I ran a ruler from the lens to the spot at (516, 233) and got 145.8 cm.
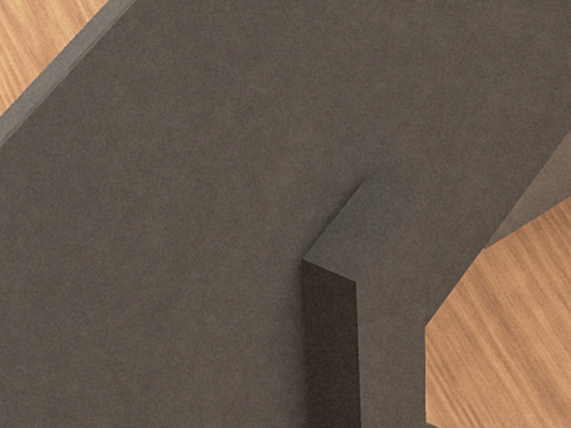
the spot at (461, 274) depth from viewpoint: 126.2 cm
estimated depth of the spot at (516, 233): 145.8 cm
